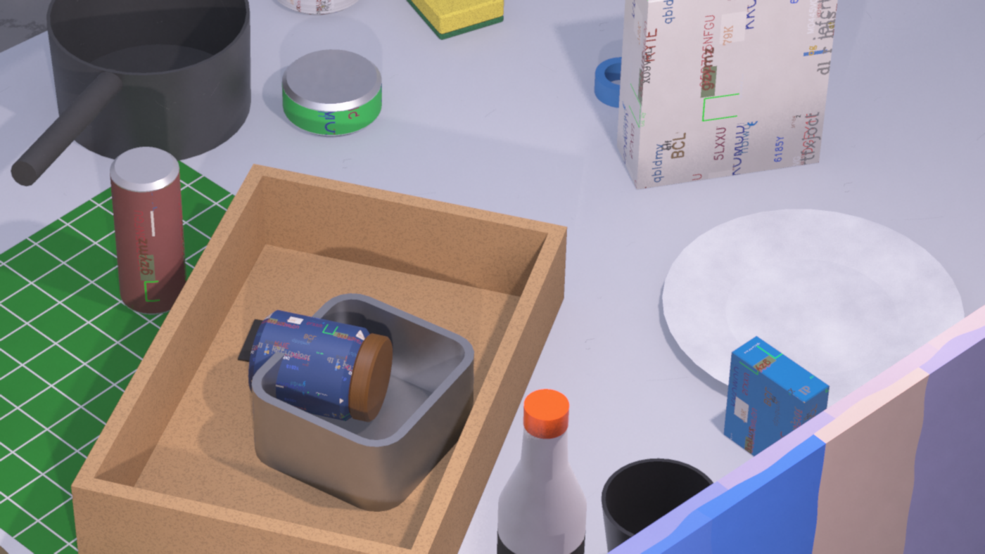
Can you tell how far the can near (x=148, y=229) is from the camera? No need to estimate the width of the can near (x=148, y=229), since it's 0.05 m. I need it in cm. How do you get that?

True size ~ 5.0 cm (as stated)
Opposite edges: (114, 233), (182, 228)
Size in pixels = sqrt((182 - 114)**2 + (233 - 228)**2) = 68 px
Focal length ~ 2980 px
Distance from the camera = focal length * true size / size in pixels = 2980 * 5.0 / 68 = 219.1 cm
